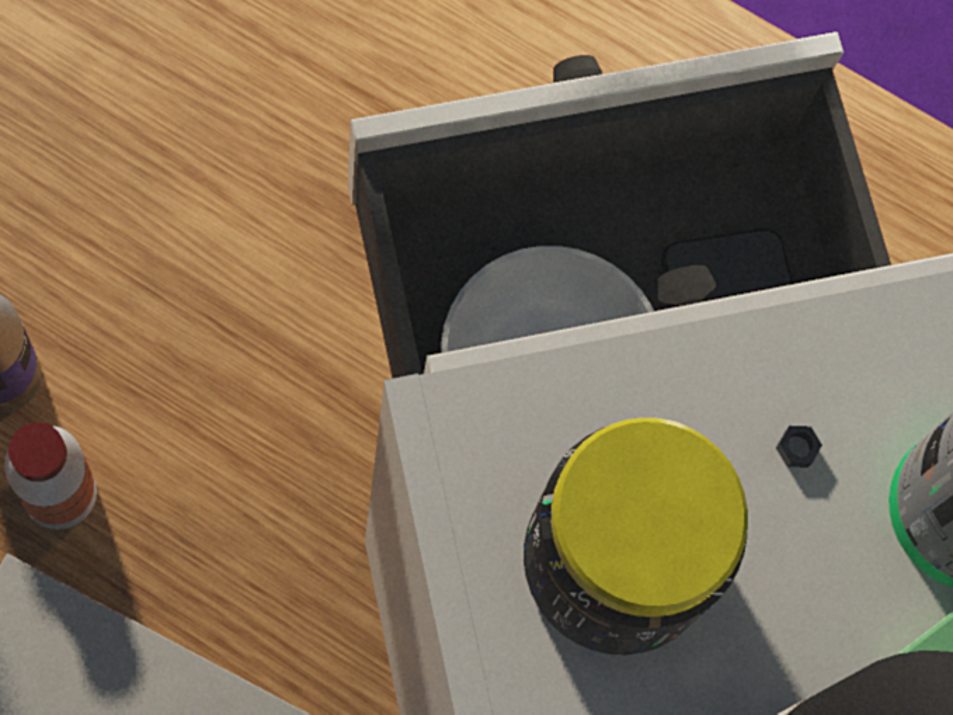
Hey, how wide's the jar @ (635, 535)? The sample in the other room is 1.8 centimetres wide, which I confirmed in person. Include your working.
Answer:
Distance from the camera: about 79.6 cm
Endpoints: (543, 490), (730, 584)
Apparent size = sqrt((730 - 543)^2 + (584 - 490)^2) = 209 px
Focal length: about 2140 px
Real size = distance from the camera * apparent size / focal length = 79.6 * 209 / 2140 = 7.8 cm
